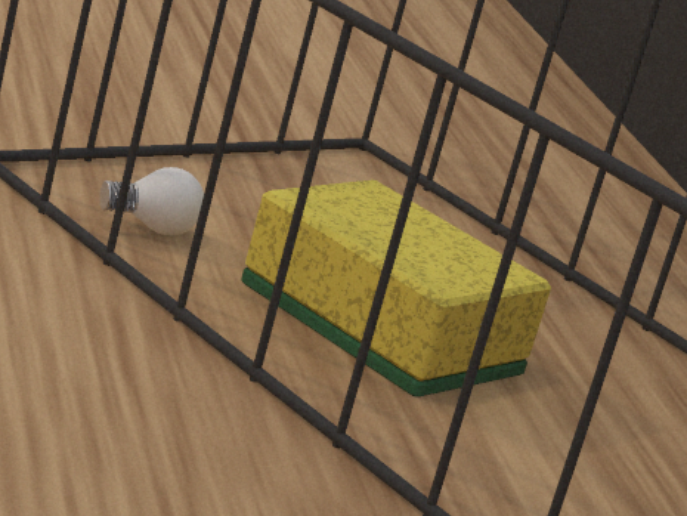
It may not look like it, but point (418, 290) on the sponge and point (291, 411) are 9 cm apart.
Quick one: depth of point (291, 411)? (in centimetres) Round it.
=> 97 cm.
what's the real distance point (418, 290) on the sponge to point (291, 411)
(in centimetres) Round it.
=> 9 cm.
